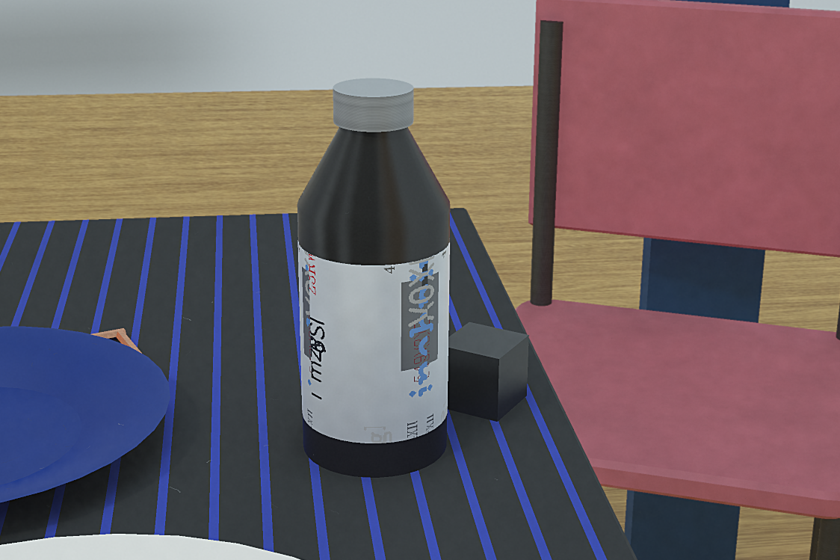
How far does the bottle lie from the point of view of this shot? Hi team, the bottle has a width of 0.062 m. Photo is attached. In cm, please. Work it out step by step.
True span ~ 6.2 cm (from the question)
Edges: (299, 278), (448, 278)
Span in the image = 448 - 299 = 149 px
Focal length ~ 1430 px
Distance from the camera = focal length * true span / span in the image = 1430 * 6.2 / 149 = 59.5 cm
